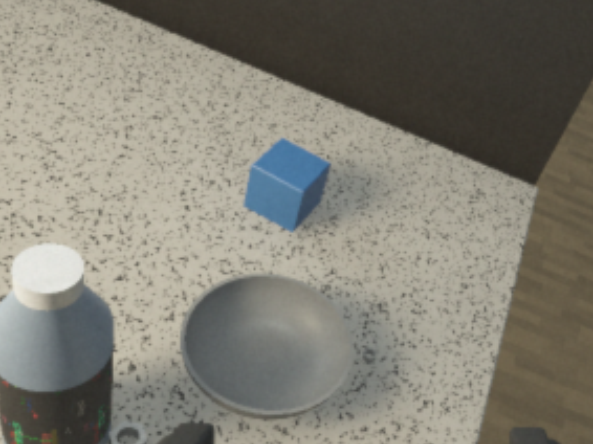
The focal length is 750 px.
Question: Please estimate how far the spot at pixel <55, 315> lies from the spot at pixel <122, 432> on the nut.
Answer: 131 mm

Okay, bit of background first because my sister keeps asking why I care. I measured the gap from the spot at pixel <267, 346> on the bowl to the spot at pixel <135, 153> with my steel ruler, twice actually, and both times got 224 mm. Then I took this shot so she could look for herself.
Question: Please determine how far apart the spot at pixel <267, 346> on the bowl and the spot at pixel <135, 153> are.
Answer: 224 mm

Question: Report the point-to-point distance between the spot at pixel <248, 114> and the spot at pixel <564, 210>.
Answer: 1473 mm

